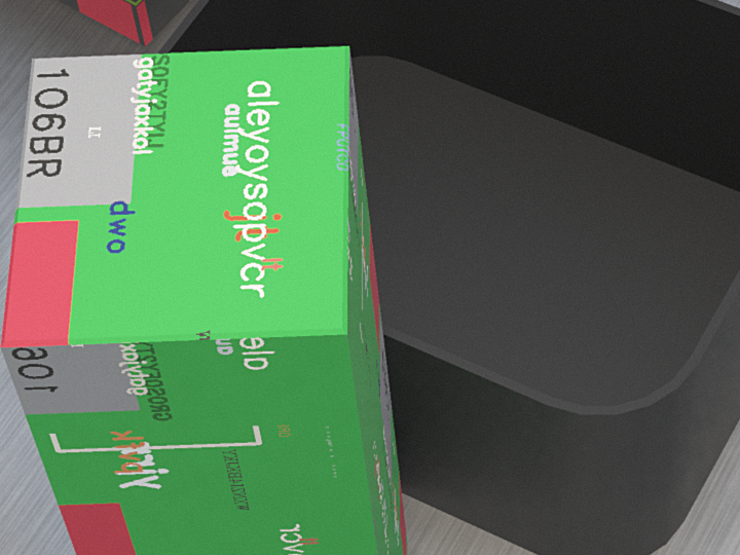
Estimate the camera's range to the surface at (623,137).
26.4 in

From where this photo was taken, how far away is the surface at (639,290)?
25.4 in

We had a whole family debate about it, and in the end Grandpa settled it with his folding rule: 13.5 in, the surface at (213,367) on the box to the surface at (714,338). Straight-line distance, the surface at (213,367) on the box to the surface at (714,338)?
13.5 in

